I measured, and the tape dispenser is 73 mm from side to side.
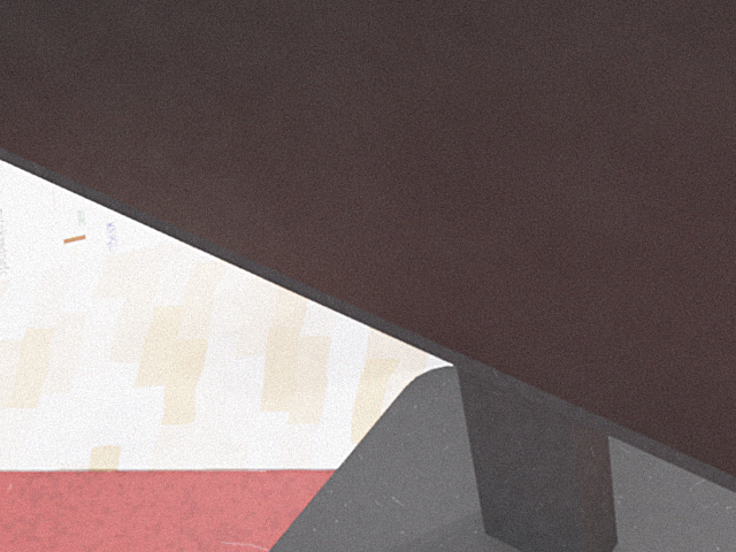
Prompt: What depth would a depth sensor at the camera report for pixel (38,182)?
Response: Roughly 1143 mm.

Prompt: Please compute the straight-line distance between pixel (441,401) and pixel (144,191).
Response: Roughly 194 mm.

